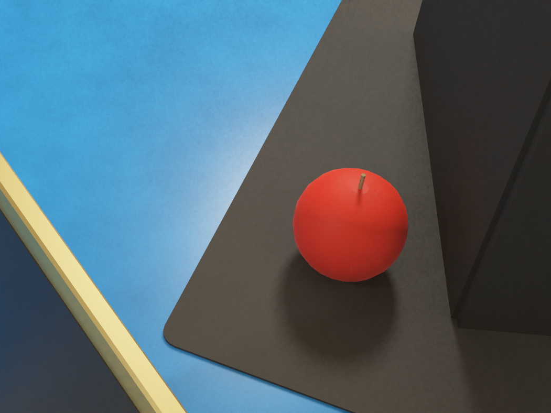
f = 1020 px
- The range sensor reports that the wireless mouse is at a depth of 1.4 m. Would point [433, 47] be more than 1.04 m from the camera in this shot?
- No.
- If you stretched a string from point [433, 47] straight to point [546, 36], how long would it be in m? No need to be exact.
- 0.23 m.
